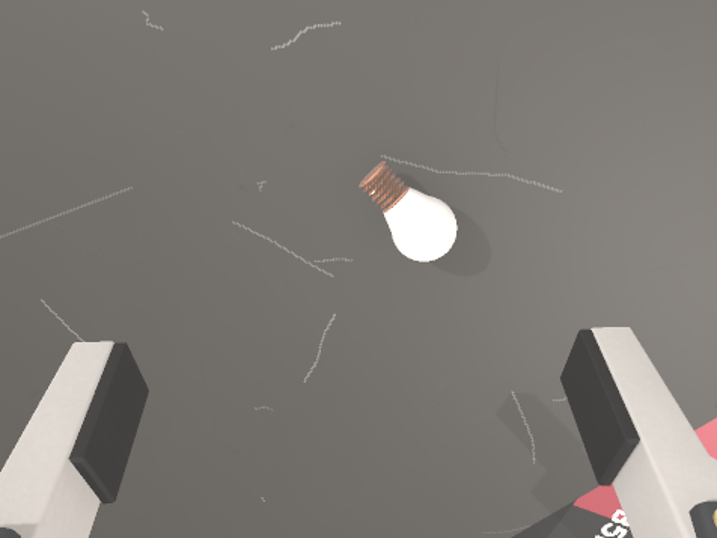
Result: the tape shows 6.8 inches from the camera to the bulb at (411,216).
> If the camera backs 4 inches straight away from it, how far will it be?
10.8 inches
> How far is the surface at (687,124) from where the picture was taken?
~6.7 inches
